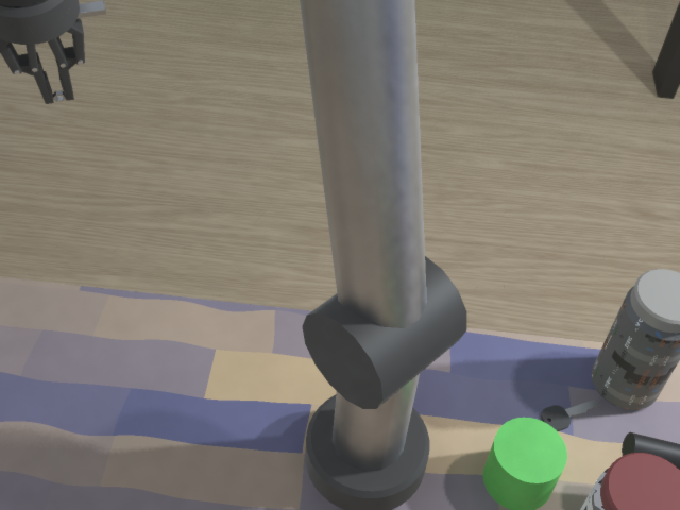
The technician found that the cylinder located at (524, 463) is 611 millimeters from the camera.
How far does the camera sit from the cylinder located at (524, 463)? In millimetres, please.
611 millimeters.
